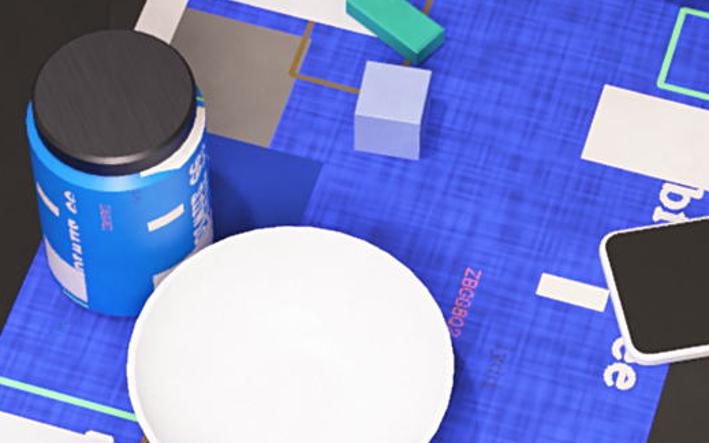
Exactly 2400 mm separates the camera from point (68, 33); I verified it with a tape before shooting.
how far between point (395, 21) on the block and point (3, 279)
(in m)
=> 0.78
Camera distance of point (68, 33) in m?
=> 2.4
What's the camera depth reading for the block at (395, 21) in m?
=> 1.57
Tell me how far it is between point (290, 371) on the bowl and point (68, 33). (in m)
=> 0.97
